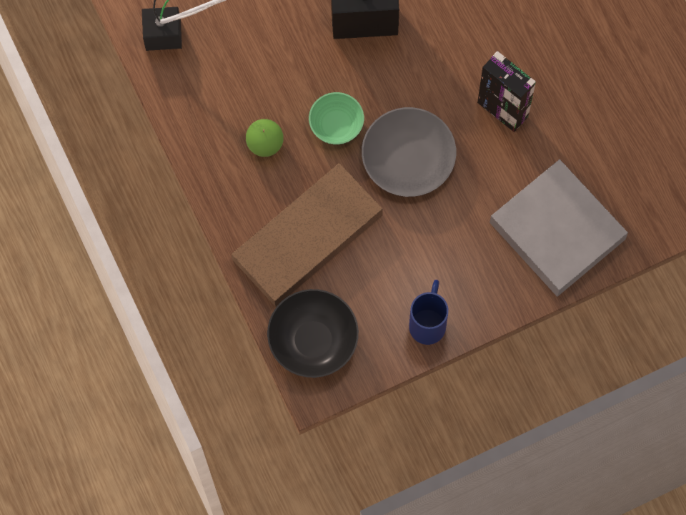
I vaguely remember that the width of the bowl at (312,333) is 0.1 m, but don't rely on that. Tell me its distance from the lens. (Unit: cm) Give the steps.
Actual span ≈ 16.0 cm
Opposite edges: (267, 333), (358, 333)
Span in pixels = 358 − 267 = 91 px
Focal length ≈ 2180 px
Distance from the camera = focal length × actual span ÷ span in pixels = 2180 × 16.0 ÷ 91 = 383.3 cm
